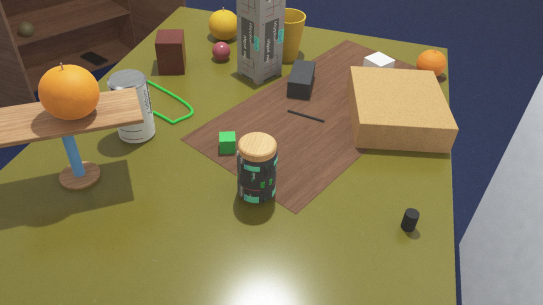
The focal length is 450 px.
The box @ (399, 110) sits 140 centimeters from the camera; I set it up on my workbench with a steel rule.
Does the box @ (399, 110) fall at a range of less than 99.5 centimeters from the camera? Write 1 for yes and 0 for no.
0
